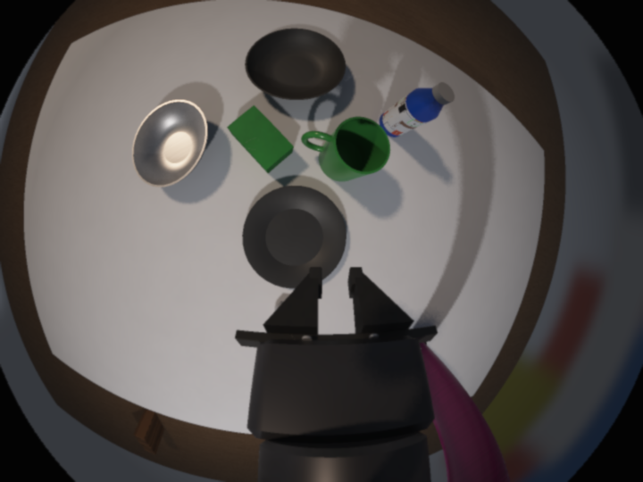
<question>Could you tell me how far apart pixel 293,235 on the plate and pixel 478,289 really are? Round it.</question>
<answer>Just about 0.52 m.</answer>
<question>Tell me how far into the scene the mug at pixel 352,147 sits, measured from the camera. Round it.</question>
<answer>0.34 m, roughly.</answer>
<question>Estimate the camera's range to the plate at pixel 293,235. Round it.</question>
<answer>Depth: 0.35 m.</answer>
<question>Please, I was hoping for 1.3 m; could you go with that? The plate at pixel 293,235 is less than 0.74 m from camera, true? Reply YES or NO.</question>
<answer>YES</answer>
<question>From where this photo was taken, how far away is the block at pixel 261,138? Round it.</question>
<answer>Around 0.28 m.</answer>
